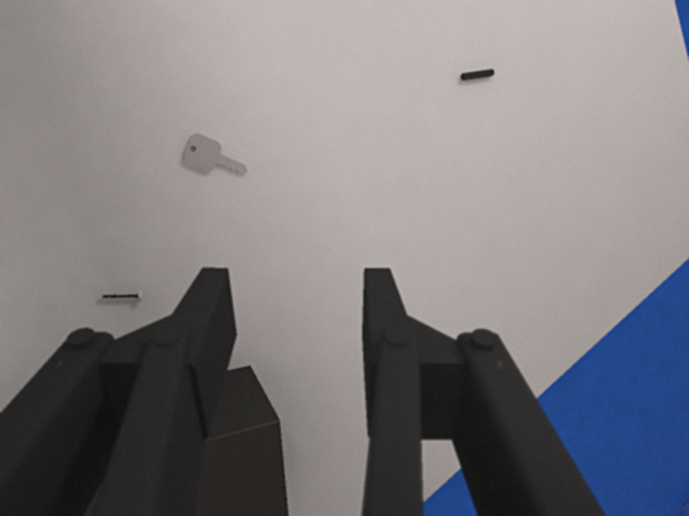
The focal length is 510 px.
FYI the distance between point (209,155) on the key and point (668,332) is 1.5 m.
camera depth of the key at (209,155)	0.312 m
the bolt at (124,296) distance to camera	0.309 m
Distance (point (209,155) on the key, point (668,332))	1.5 m
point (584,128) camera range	0.426 m
